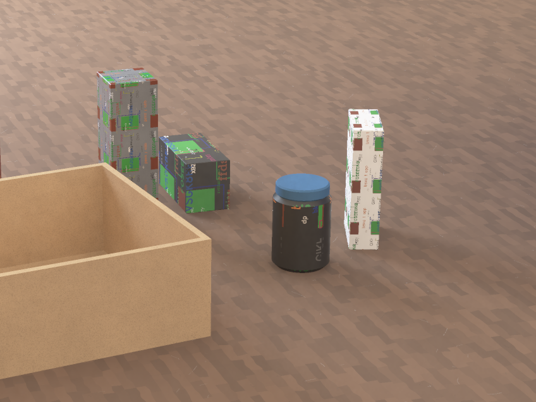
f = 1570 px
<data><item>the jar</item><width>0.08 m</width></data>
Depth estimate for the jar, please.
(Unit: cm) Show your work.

Actual span = 8.0 cm, as given
Edges: (272, 222), (331, 224)
Span in pixels = sqrt((331 - 272)**2 + (224 - 222)**2) = 59 px
Depth = focal length * actual span / span in pixels = 1570 * 8.0 / 59 = 212.9 cm
